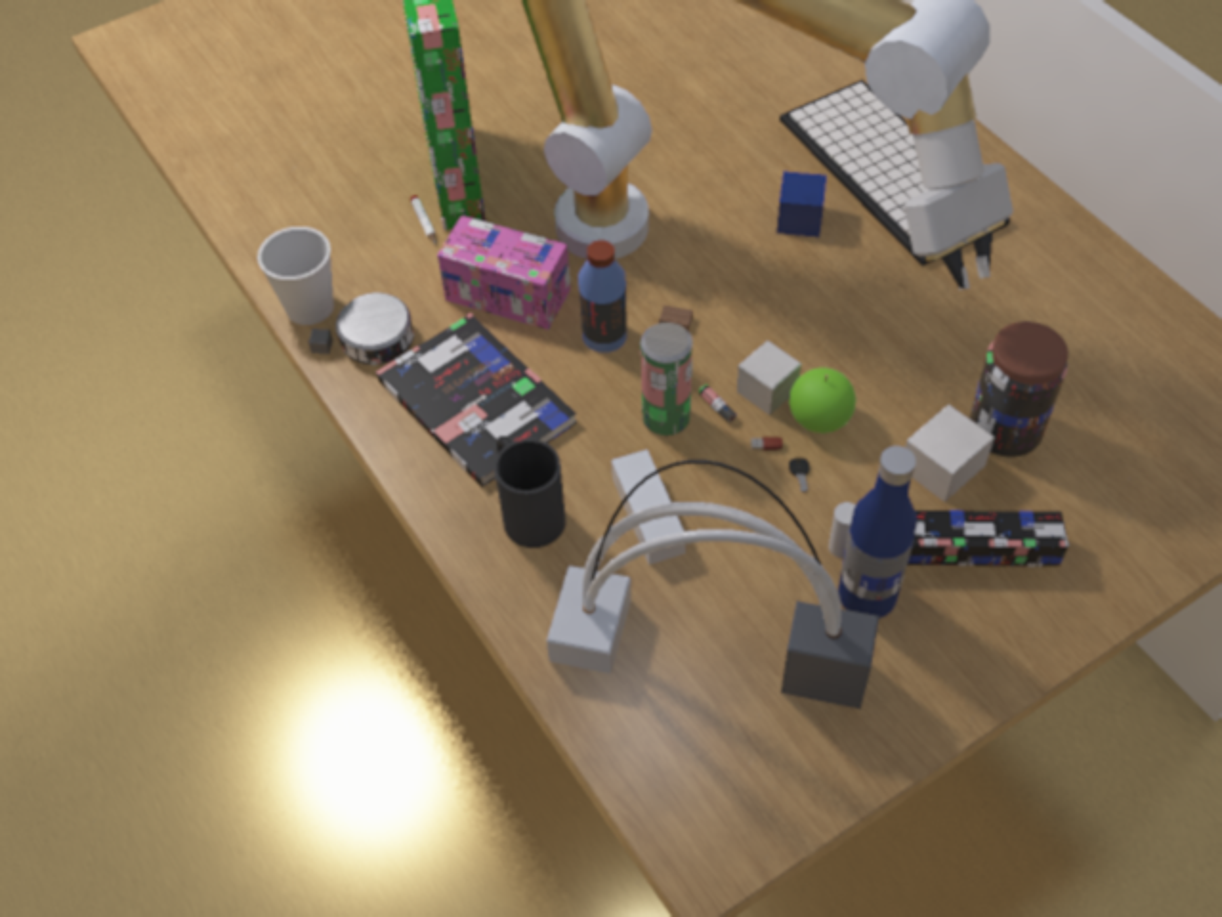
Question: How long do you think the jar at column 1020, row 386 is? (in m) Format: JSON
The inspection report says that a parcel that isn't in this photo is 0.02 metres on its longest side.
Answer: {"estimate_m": 0.15}

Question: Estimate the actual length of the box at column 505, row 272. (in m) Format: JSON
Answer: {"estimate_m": 0.15}

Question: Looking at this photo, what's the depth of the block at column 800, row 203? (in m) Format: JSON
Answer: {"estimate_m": 1.7}

